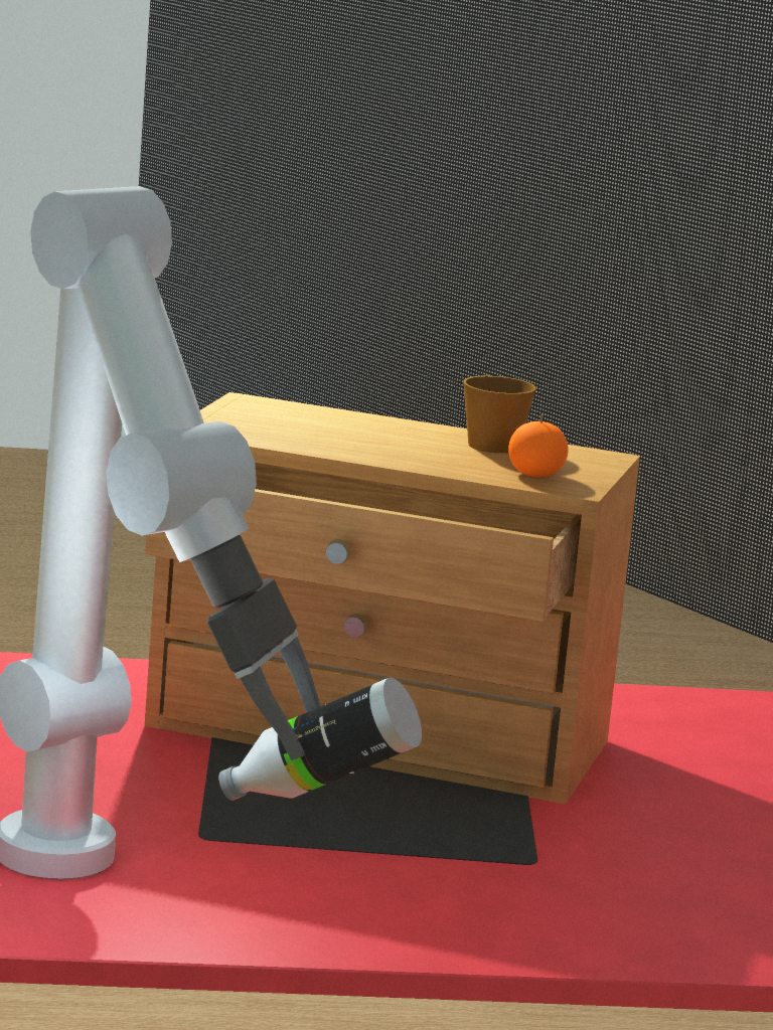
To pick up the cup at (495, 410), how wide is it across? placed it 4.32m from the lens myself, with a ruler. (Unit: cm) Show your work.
Distance from the camera = 432.0 cm, as given
Edges: (466, 414), (527, 414)
Size in the image = 527 − 466 = 61 px
Focal length ≈ 2930 px
Real size = distance from the camera × size in the image ÷ focal length = 432.0 × 61 ÷ 2930 = 9.0 cm
